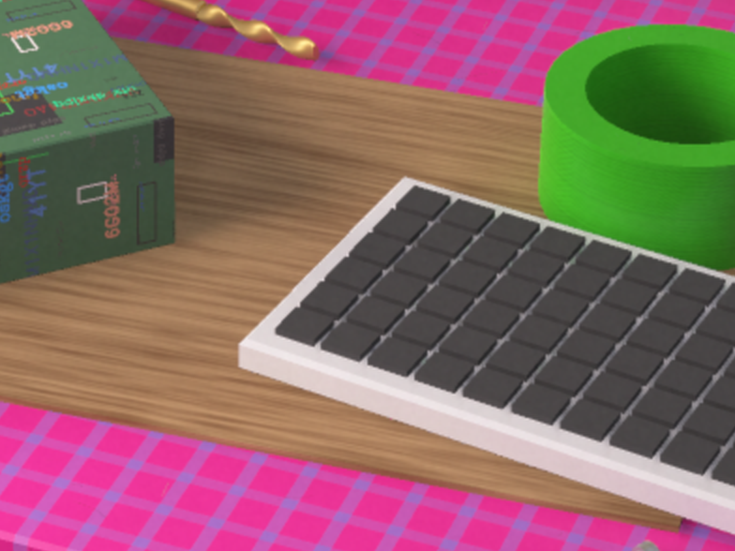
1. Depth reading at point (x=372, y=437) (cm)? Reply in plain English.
About 118 centimeters.
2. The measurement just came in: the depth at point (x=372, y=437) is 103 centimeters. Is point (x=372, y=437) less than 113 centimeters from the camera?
Yes
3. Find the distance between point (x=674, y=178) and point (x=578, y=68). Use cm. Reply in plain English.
7 centimeters
